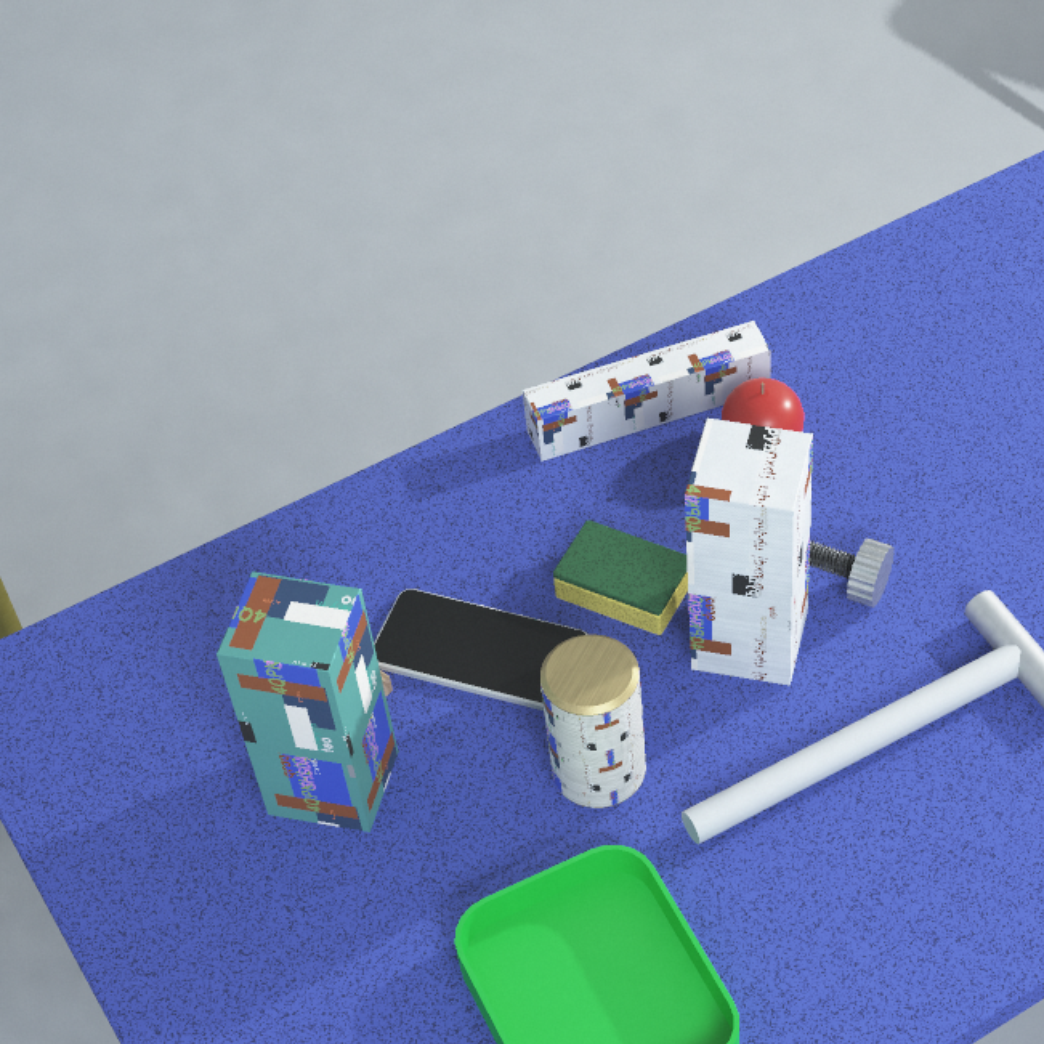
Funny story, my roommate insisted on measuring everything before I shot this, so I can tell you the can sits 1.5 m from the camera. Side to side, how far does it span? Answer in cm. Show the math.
Distance from the camera = 150.0 cm (from the question)
Opposite edges: (547, 725), (641, 717)
Span in the image = √((641 − 547)² + (725 − 717)²) = 94 px
Focal length ≈ 2240 px
True span = distance from the camera × span in the image / focal length = 150.0 × 94 / 2240 = 6.3 cm
